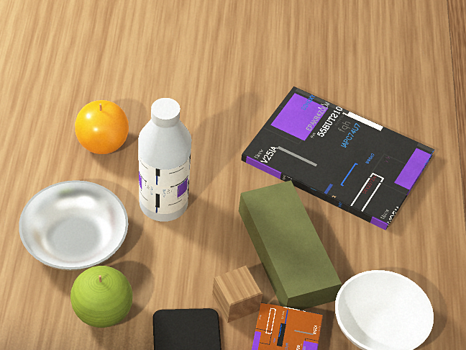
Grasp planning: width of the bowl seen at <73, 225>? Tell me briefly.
roughly 12.3 cm

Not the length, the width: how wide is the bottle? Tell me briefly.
About 5.5 cm across.

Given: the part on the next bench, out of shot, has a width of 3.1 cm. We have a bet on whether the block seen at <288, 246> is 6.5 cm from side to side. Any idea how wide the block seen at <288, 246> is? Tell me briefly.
Somewhere near 6.8 cm.

